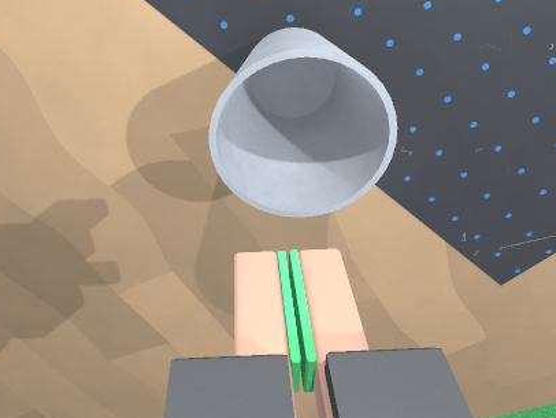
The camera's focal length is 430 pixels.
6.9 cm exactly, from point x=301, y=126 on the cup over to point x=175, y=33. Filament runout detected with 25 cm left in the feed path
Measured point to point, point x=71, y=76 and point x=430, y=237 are 20.7 cm apart.
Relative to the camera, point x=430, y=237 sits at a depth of 25.2 cm.
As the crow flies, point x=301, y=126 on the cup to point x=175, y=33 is 6.9 cm.
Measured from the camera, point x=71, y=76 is 19 cm away.
